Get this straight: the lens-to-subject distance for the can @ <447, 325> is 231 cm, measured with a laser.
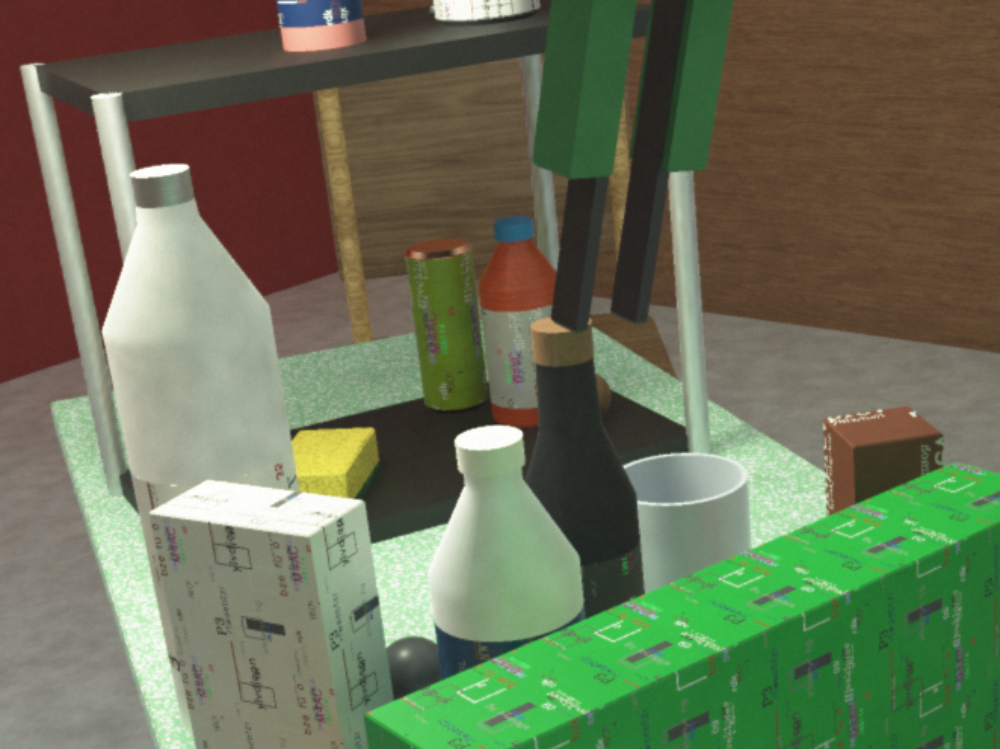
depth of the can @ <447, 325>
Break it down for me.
Distance: about 231.0 cm (as stated)
So the depth is 231.0 cm.
